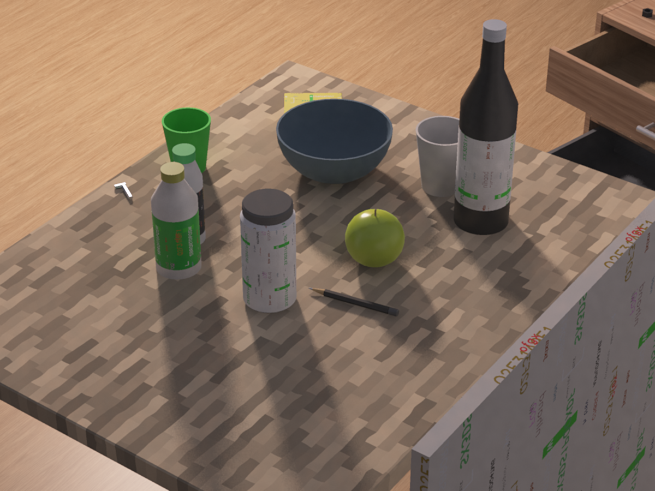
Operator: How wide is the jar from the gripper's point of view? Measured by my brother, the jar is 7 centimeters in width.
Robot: 7 centimeters
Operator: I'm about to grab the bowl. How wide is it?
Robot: About 16 centimeters
